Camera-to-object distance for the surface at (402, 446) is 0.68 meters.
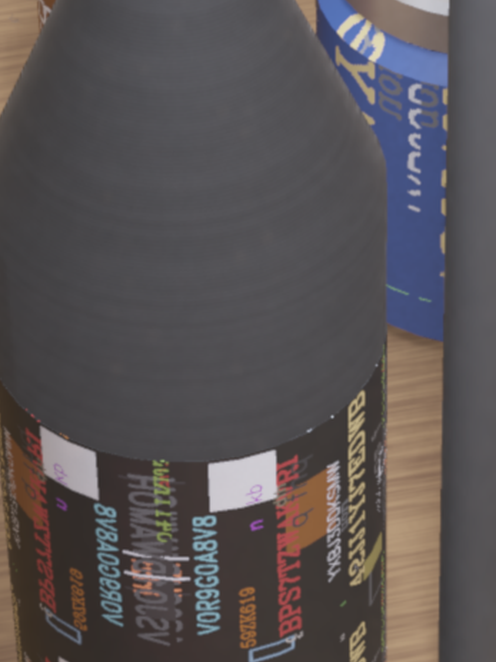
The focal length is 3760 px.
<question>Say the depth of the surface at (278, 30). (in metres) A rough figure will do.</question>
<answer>0.49</answer>
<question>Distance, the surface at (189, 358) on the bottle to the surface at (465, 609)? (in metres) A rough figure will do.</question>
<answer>0.12</answer>
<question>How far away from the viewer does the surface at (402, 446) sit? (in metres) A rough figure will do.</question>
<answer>0.68</answer>
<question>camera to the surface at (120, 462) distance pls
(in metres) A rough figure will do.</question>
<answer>0.52</answer>
